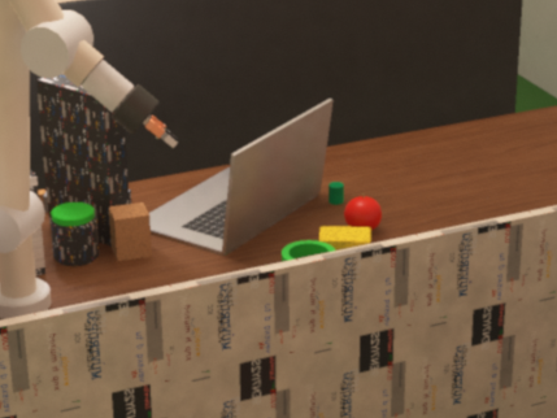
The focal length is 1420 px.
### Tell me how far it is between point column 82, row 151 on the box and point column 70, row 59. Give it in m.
About 0.51 m

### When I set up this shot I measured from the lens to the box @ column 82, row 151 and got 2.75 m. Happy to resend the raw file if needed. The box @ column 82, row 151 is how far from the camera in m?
2.75 m

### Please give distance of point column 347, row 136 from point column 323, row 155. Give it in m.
About 0.55 m

